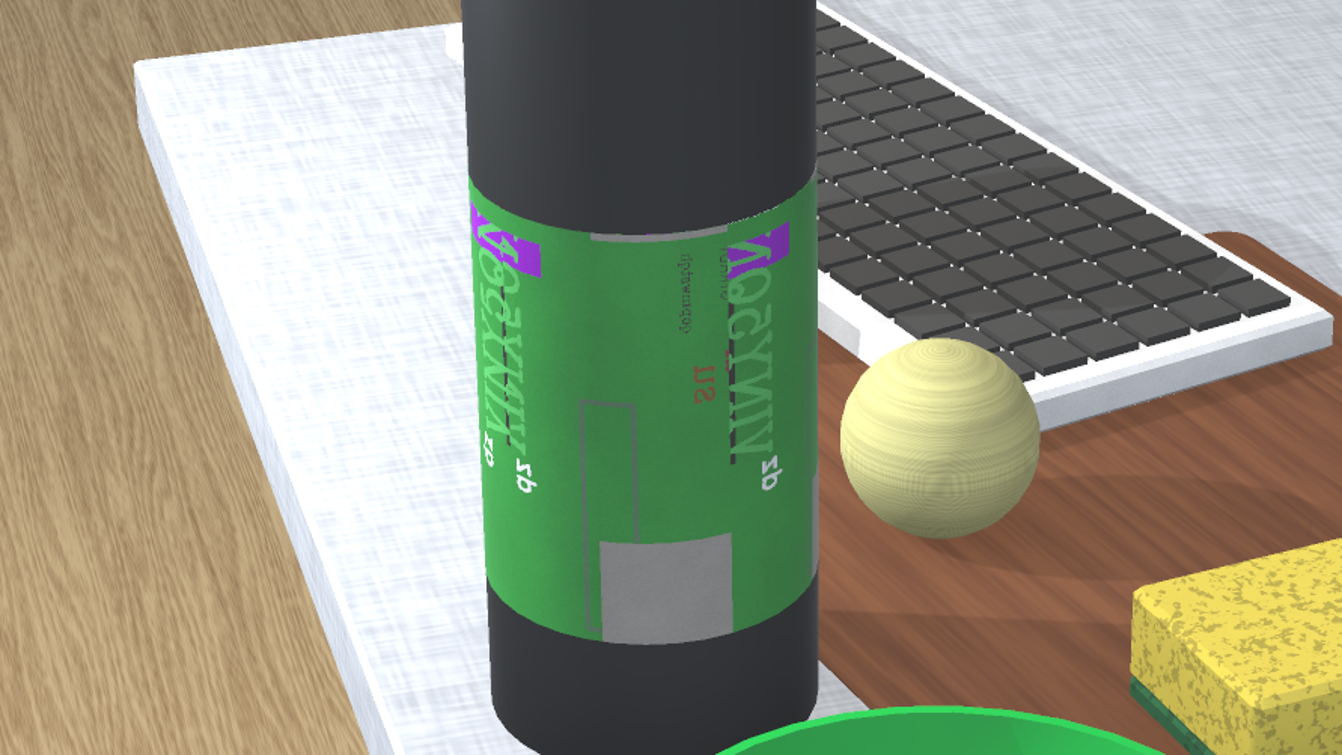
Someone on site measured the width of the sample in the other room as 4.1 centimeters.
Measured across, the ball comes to 5.5 centimeters.
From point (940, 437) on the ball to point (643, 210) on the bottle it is 17.7 centimeters.
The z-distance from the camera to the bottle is 94.6 centimeters.
